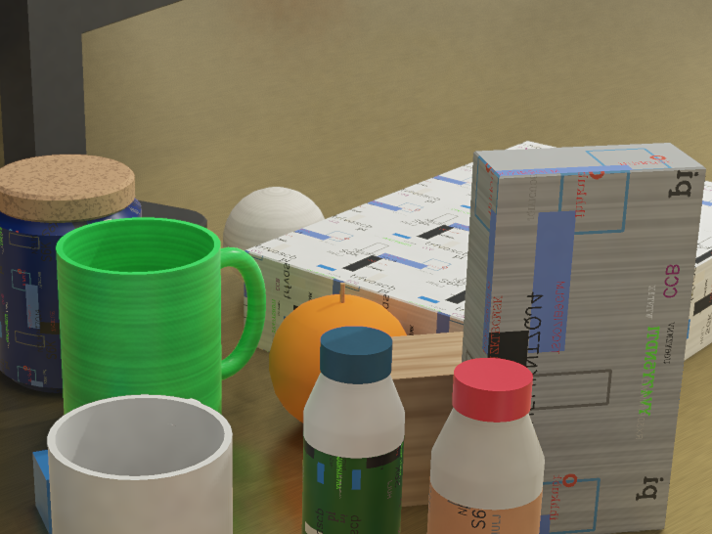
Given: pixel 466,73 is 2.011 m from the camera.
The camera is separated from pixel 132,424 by 0.854 m.
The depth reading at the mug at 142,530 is 0.773 m.
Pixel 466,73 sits 2.011 m from the camera.
